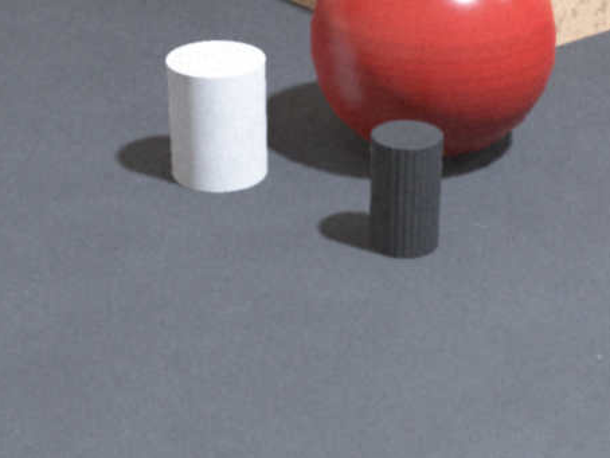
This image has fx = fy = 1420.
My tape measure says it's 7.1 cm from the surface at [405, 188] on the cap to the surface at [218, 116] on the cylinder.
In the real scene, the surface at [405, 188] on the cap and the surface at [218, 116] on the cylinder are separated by 7.1 cm, point to point.
